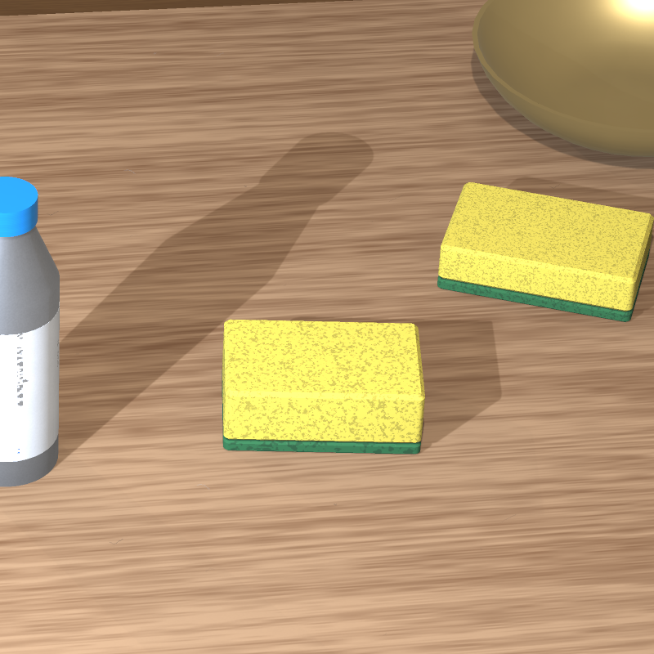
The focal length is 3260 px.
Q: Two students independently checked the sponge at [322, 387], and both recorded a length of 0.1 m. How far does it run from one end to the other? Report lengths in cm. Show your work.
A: True span ≈ 10.0 cm, as given
Answer: 10.0 cm
